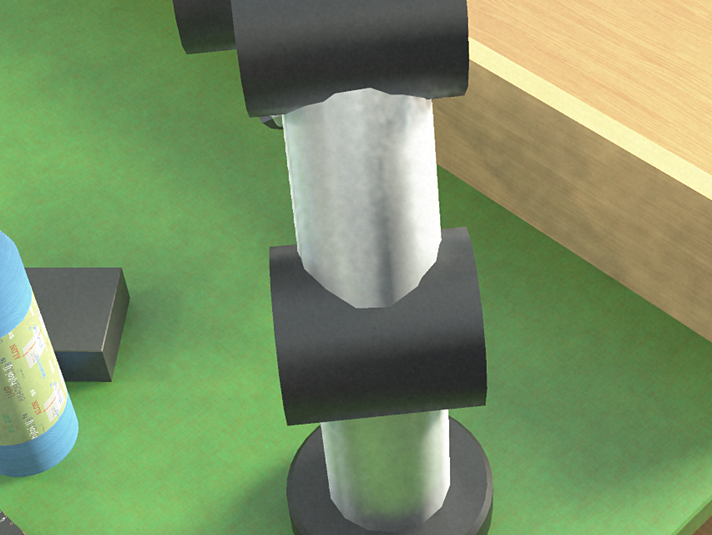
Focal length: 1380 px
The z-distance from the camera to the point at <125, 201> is 1.21 metres.
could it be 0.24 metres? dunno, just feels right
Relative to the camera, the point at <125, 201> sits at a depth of 1.21 metres.
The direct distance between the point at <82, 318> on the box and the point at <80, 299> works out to 0.02 metres.
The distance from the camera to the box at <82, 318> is 1.07 metres.
